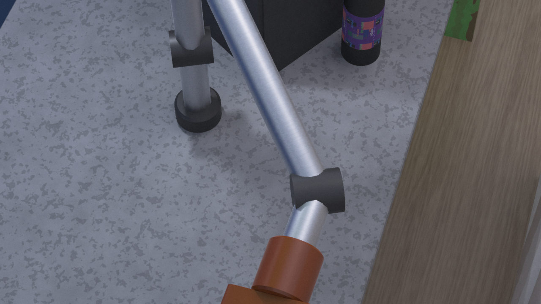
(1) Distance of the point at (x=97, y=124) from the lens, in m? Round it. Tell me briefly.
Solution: About 1.8 meters.
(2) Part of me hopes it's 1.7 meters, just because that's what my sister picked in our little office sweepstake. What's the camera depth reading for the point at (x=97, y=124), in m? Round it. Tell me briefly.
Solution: Roughly 1.8 meters from the viewpoint.
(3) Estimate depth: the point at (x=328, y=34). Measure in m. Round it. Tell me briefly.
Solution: About 1.8 meters from the camera.
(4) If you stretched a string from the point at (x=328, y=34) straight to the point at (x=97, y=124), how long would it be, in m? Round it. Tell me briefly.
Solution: Estimated: 0.4 meters.
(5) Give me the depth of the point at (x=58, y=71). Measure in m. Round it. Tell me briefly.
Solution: Roughly 1.8 meters.
